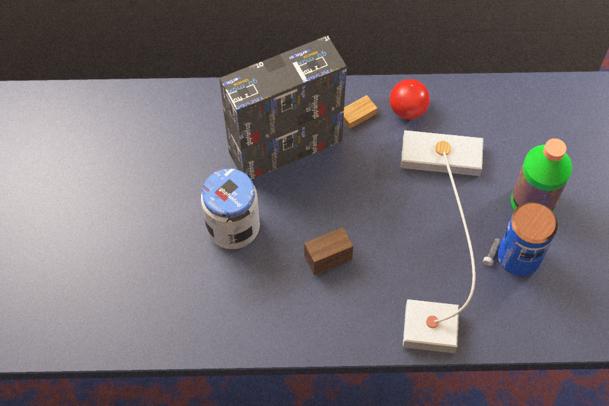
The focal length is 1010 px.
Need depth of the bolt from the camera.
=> About 153 centimeters
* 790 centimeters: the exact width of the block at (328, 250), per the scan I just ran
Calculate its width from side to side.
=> About 7 centimeters, going by the photo. Is 790 centimeters a typo?
